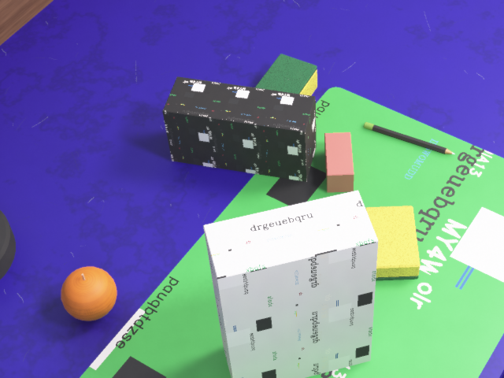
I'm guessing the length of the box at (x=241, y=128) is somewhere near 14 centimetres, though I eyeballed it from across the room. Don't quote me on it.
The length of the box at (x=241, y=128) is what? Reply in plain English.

About 19.1 centimetres, I think.

